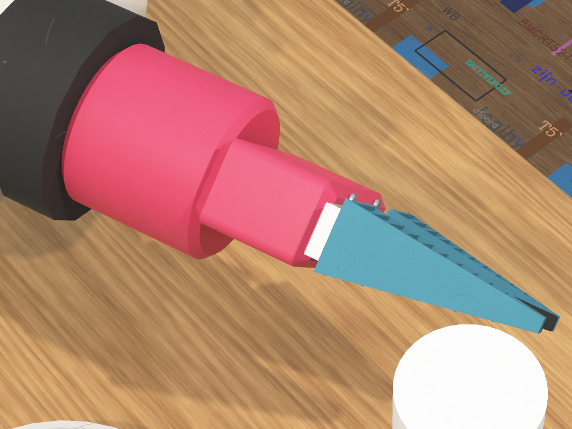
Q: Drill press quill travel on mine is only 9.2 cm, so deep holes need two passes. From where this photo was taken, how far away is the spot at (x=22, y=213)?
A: 72.7 cm
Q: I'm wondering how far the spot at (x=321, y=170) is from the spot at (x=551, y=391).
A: 15.8 cm
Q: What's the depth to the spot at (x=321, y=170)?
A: 57 cm
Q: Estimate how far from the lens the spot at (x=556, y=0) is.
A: 204.5 cm
